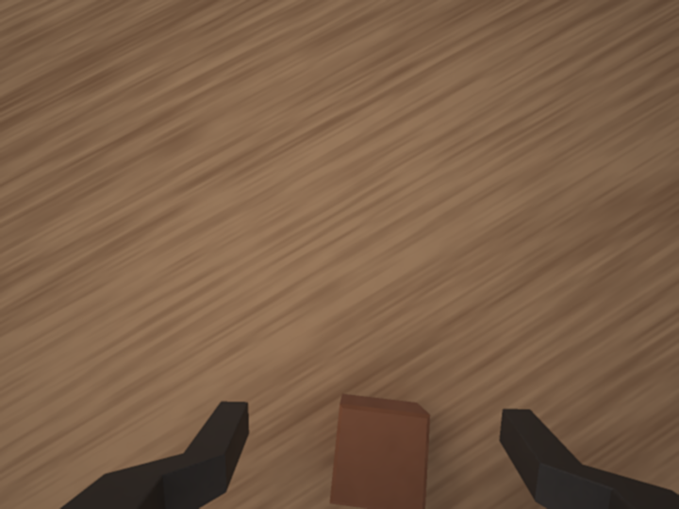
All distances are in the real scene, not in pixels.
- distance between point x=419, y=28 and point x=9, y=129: 23 centimetres.
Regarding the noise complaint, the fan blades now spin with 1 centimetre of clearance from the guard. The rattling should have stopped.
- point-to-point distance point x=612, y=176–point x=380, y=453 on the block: 17 centimetres.
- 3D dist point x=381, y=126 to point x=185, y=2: 14 centimetres.
